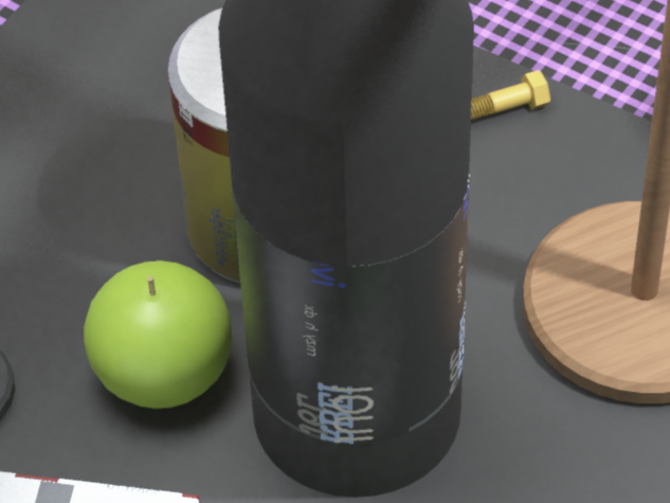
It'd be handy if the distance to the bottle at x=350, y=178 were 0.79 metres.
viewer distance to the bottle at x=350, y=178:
0.795 metres
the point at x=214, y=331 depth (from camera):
0.955 metres
